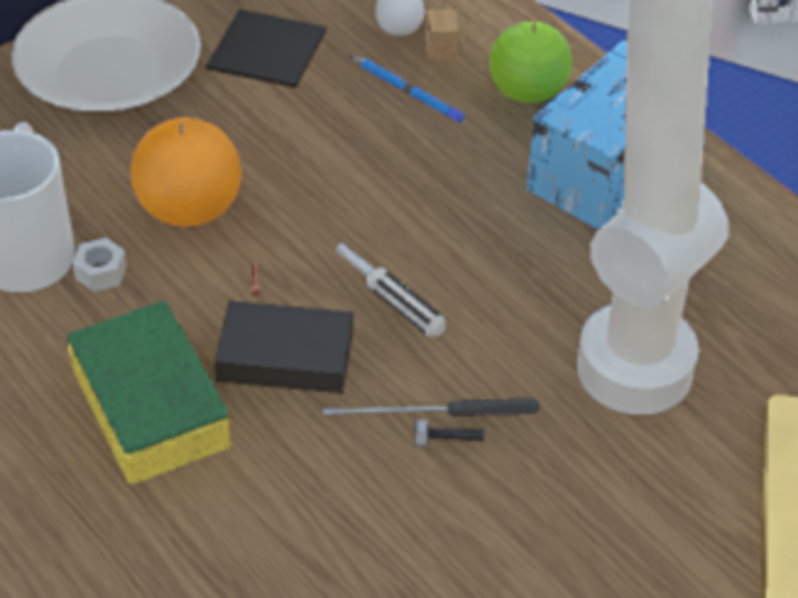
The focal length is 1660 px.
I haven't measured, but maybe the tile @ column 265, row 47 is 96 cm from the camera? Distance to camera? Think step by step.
True size ~ 7.3 cm
Endpoints: (224, 39), (310, 57)
Size in the image = sqrt((310 - 224)**2 + (57 - 39)**2) = 88 px
Depth = focal length * true size / size in the image = 1660 * 7.3 / 88 = 137.7 cm
